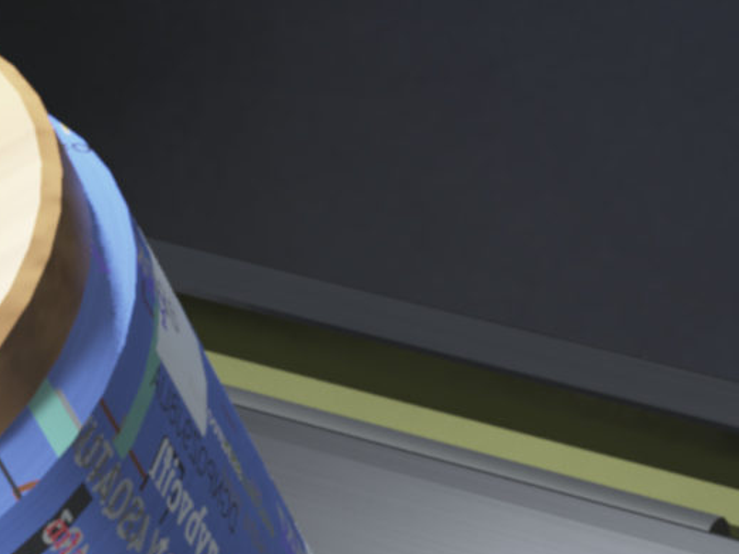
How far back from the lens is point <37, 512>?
around 46.5cm

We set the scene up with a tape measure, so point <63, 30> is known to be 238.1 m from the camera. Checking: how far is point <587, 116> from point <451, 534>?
around 164.9cm

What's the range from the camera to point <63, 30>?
Roughly 238.1cm. The 238.1 m figure must have the wrong number or unit.

